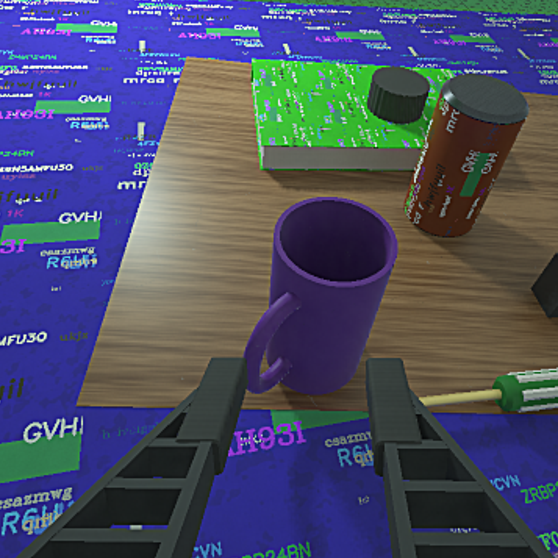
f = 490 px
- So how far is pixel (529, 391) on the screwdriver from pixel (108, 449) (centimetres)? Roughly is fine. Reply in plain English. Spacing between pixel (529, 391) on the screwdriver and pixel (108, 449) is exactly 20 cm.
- The answer is 20 cm.
